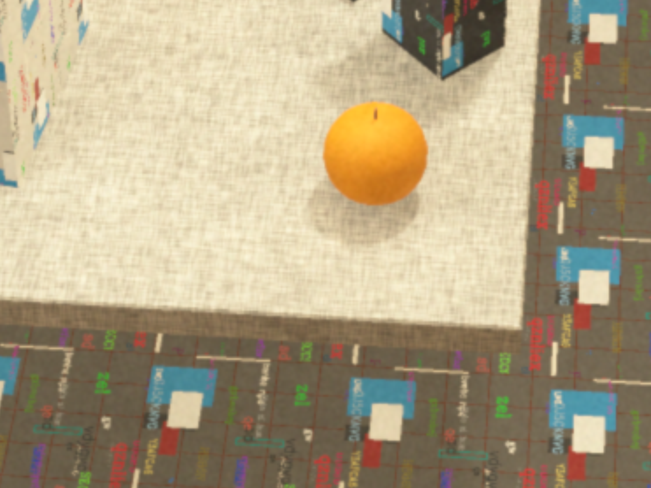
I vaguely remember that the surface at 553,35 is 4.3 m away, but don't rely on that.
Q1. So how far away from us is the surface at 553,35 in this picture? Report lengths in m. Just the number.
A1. 3.61

